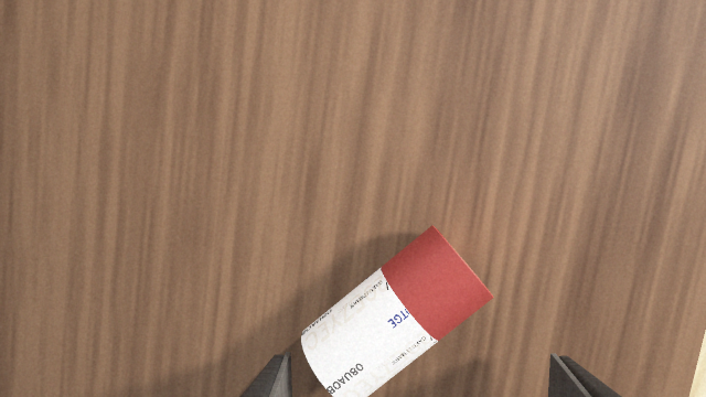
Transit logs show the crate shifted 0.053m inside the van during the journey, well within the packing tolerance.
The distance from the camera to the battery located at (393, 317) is 0.115m.
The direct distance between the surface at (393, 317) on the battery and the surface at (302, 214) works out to 0.043m.
